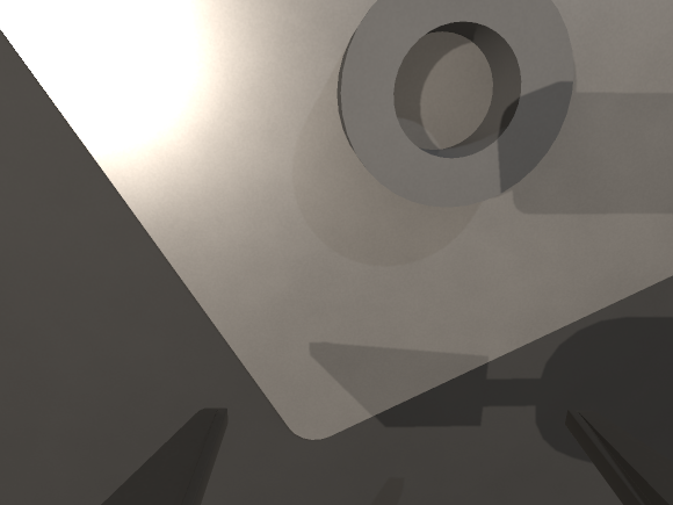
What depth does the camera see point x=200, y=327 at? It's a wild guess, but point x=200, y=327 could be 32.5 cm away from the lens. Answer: 15.4 cm
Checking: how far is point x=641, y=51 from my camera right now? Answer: 13.1 cm
